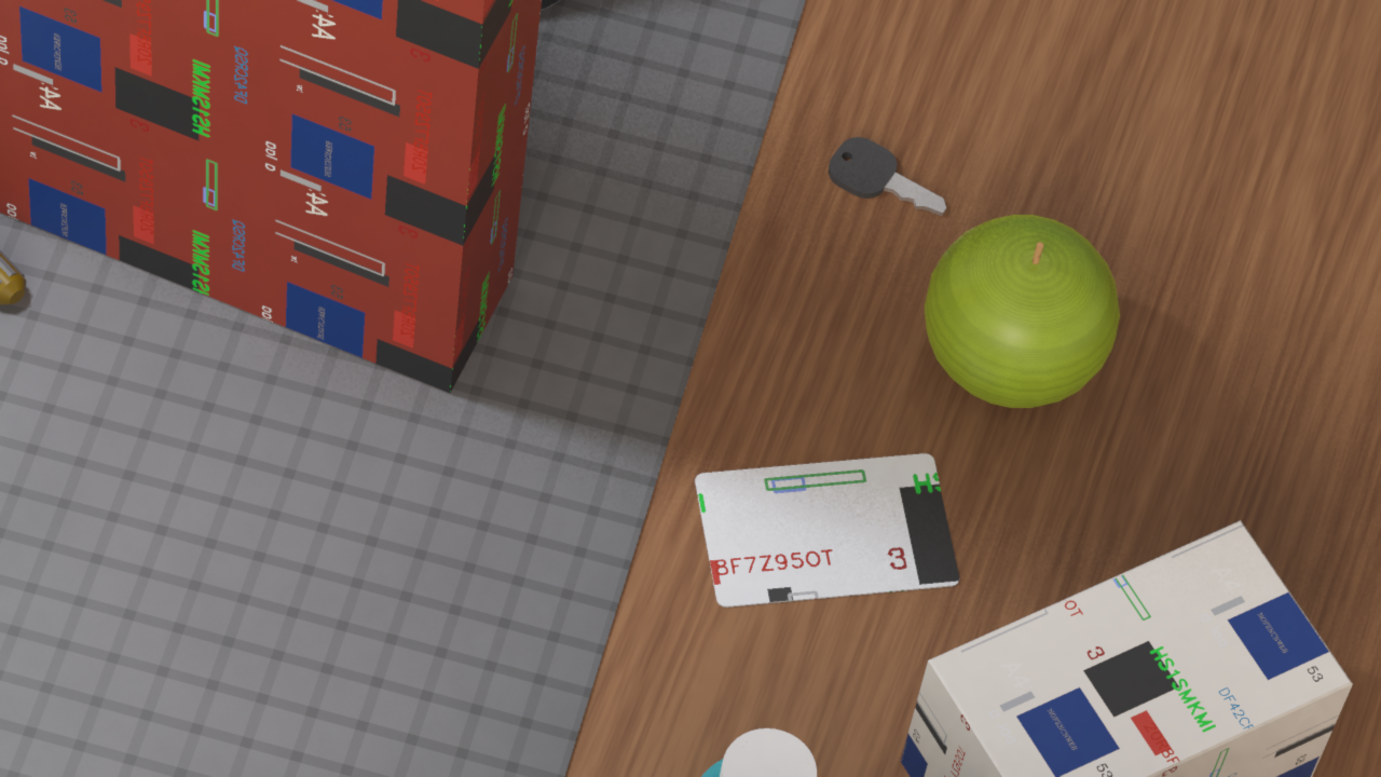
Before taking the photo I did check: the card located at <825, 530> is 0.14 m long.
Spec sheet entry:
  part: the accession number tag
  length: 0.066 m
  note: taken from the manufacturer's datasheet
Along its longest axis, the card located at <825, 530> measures 0.14 m.
